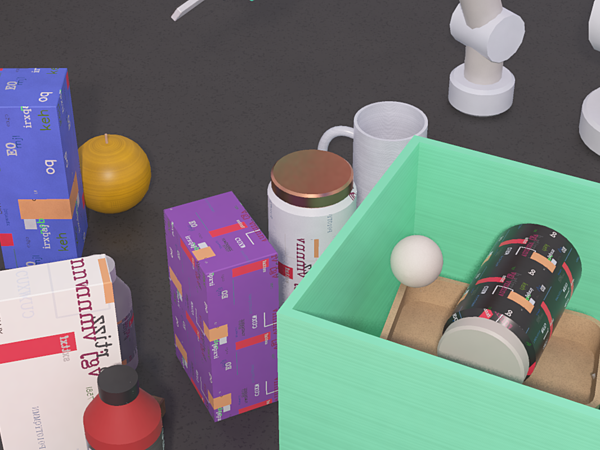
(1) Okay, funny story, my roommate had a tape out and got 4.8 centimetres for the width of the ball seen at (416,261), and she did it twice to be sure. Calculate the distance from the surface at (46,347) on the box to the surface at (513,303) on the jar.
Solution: 40.3 centimetres
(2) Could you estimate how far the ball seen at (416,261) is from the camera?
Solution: 116.8 centimetres
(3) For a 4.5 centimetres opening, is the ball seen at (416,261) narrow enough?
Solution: nope
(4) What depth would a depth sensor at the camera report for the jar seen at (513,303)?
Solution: 109.2 centimetres
